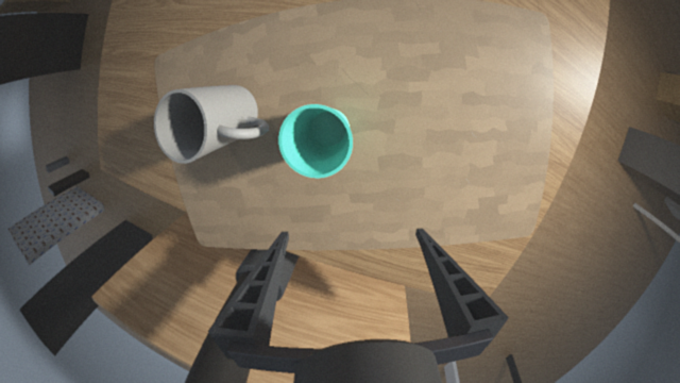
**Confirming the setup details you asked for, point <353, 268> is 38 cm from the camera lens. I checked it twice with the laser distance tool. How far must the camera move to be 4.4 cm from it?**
33.6 cm.

